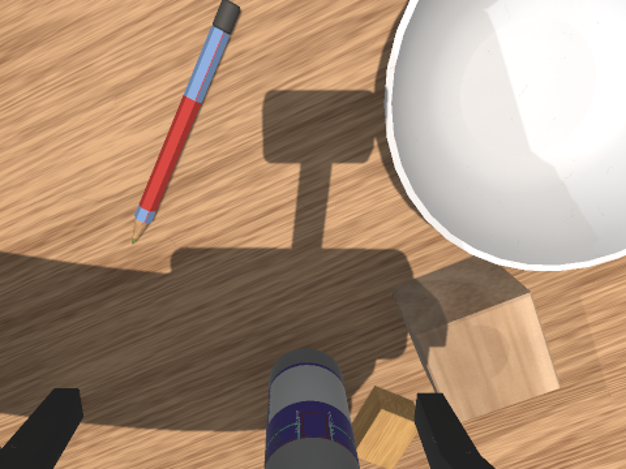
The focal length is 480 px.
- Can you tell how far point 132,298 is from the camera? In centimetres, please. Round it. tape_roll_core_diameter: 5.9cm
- Around 27cm.
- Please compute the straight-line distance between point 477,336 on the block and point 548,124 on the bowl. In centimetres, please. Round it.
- Around 11cm.
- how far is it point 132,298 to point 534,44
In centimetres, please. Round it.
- Around 25cm.
